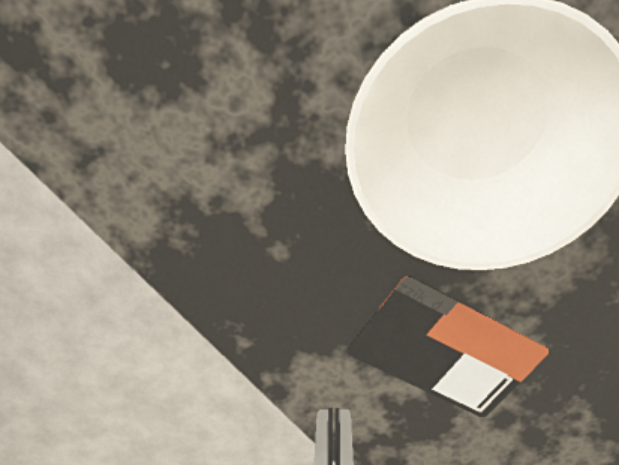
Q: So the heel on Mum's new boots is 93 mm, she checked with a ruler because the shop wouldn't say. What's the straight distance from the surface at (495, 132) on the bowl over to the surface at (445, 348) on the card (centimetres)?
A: 11.5
